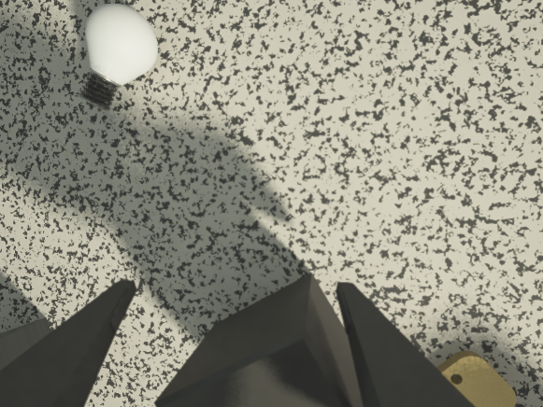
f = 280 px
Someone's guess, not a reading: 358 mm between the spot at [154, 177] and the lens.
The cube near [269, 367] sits 70 mm from the camera.
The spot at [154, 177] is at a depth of 125 mm.
